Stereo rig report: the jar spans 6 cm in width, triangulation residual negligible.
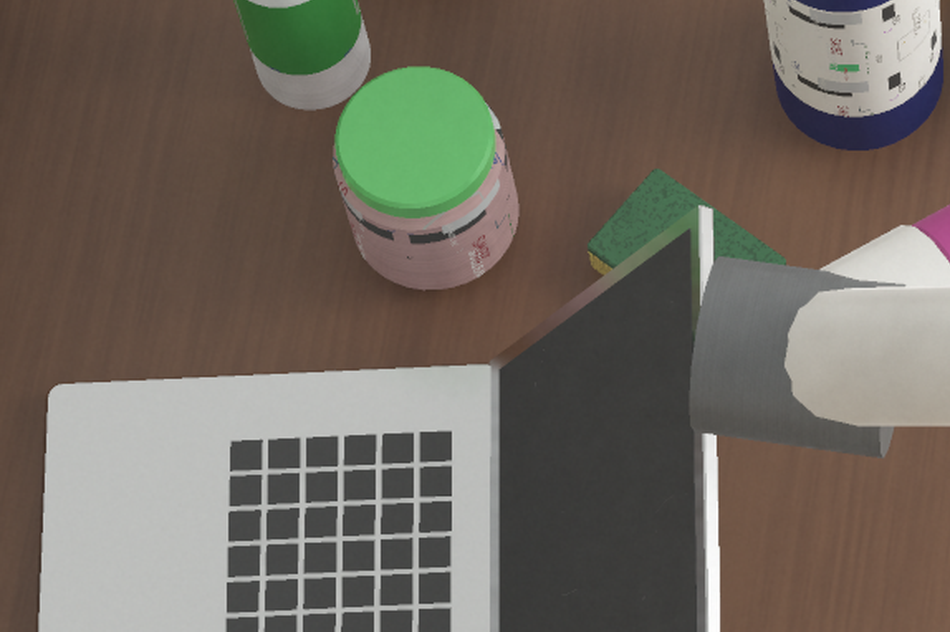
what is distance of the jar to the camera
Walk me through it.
Actual size = 6.0 cm (from the question)
Endpoints: (342, 201), (506, 154)
Size in the image = √((506 − 342)² + (201 − 154)²) = 171 px
Focal length ≈ 5410 px
Depth = focal length × actual size / size in the image = 5410 × 6.0 / 171 = 189.8 cm
